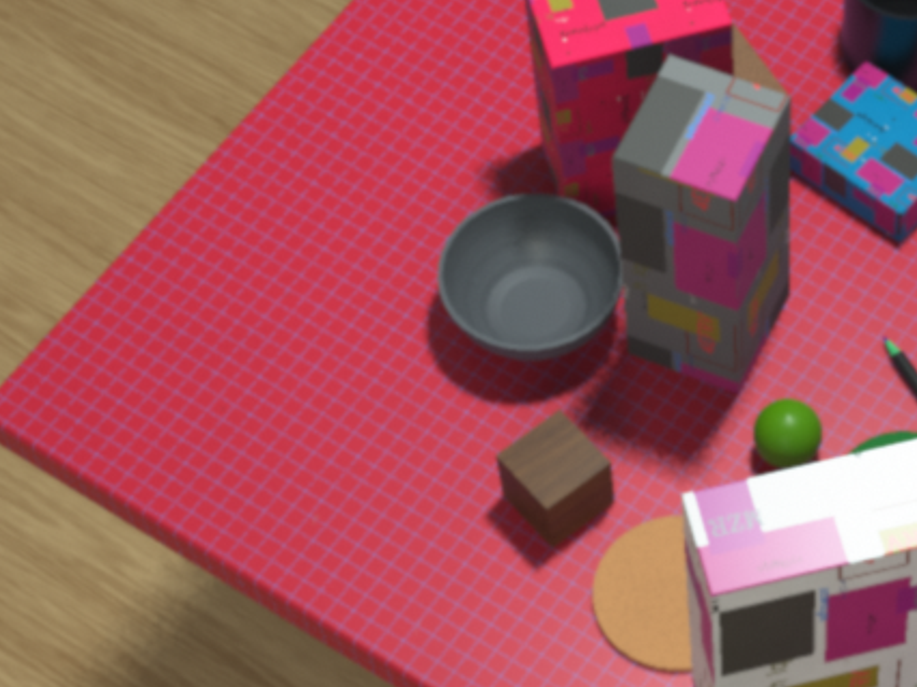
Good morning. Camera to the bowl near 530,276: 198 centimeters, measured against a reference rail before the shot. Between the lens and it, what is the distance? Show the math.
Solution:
Depth ≈ 198.0 cm (as stated)
There's nothing to calculate: the depth is 198.0 cm.
